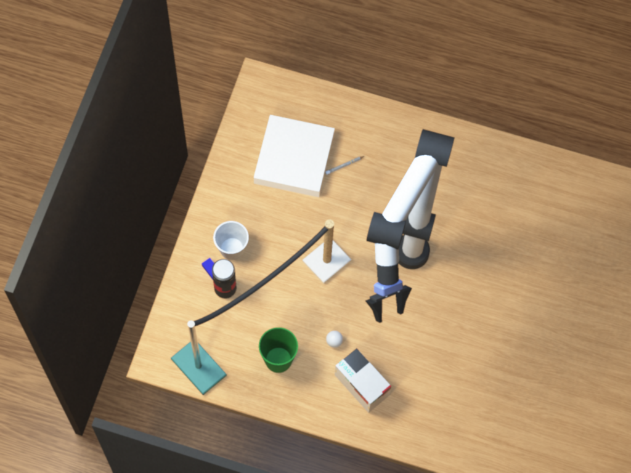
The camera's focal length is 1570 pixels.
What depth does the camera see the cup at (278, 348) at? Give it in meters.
3.67 meters
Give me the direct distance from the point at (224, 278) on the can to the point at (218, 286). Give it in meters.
0.05 meters
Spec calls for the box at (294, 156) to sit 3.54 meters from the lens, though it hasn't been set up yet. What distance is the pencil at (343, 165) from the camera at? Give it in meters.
3.84 meters
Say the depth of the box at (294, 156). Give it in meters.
3.81 meters
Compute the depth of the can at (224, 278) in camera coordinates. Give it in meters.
3.59 meters
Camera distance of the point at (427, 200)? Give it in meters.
3.43 meters
